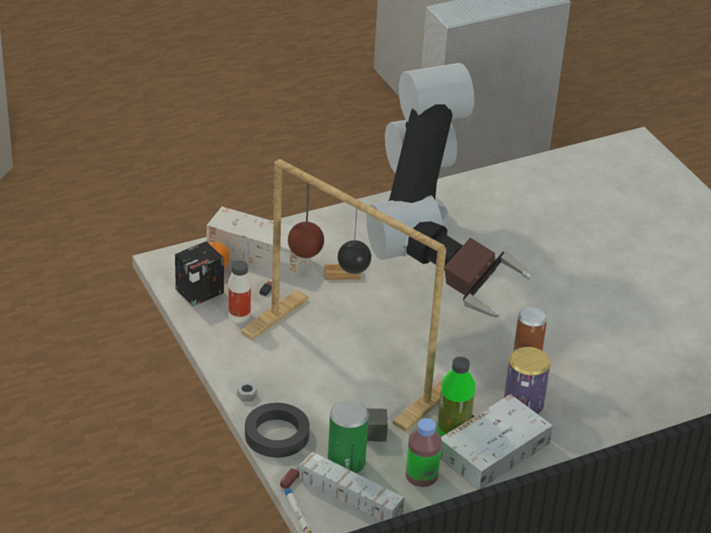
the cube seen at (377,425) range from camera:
3.03 m.
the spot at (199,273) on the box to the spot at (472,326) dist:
0.53 m.
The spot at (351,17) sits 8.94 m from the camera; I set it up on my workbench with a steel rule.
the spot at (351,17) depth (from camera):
8.94 m.
